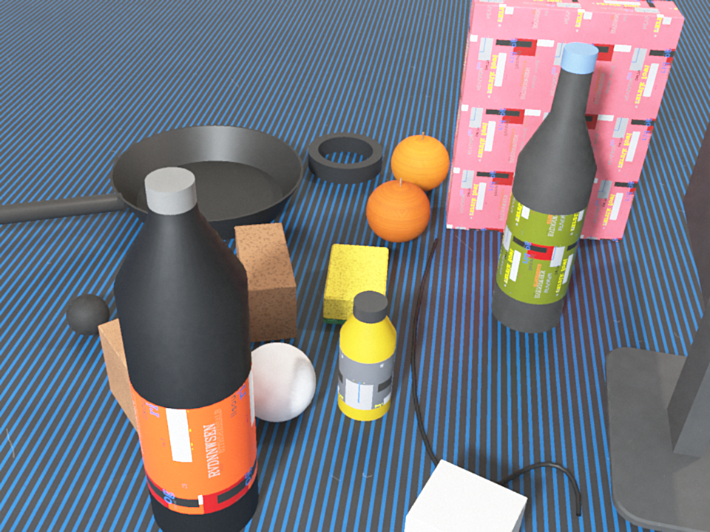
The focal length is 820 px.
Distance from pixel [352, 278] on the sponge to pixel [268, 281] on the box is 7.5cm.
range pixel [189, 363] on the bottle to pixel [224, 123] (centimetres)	54.1
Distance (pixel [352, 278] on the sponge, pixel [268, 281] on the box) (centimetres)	7.5
